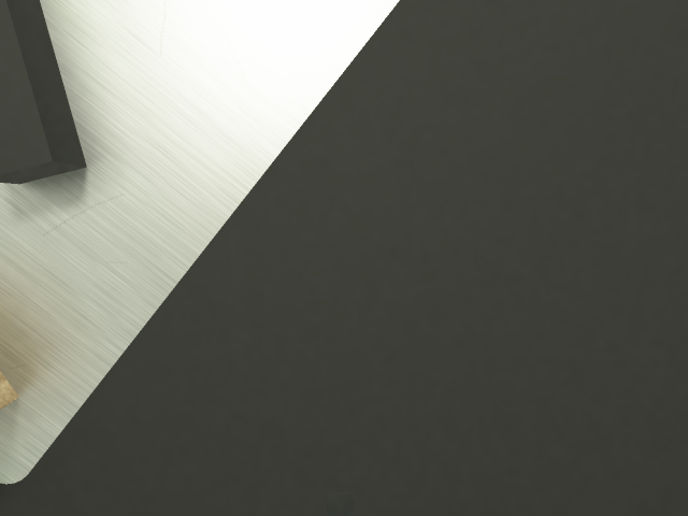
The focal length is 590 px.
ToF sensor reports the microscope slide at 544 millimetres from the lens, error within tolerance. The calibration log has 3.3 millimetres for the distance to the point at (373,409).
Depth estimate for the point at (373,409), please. That 3.3 millimetres doesn't fit this picture. I'd estimate 243 millimetres.
